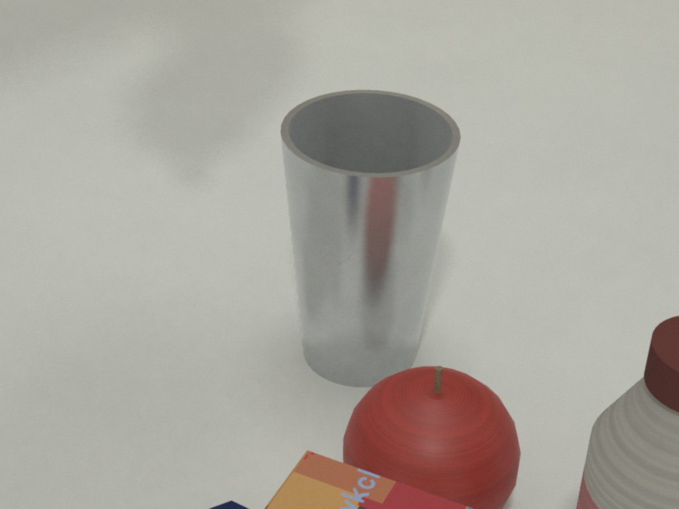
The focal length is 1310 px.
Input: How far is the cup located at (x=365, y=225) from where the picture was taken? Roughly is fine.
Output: About 19 in
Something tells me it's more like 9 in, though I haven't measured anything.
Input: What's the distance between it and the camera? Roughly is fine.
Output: About 19 in
